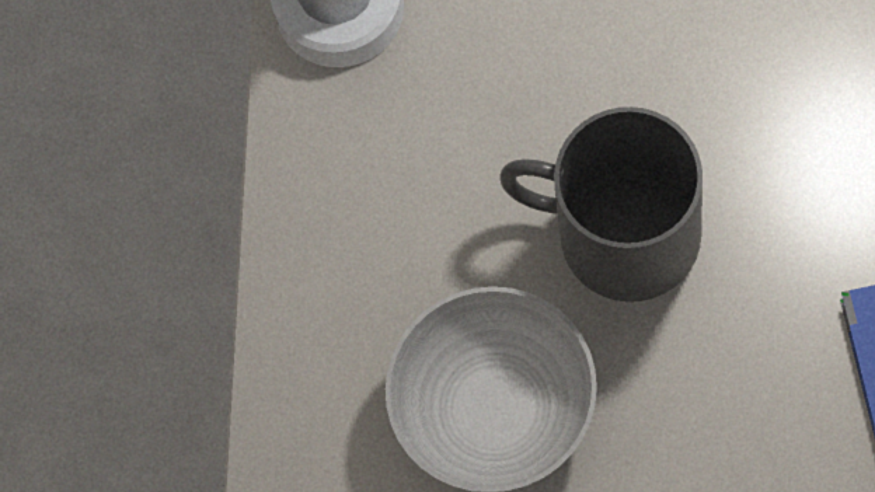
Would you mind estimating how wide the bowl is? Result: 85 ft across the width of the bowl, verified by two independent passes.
85 ft can't be right. It looks like about 0.4 ft.
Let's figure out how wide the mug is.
0.3 ft.
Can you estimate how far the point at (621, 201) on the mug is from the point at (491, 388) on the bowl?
0.5 ft.
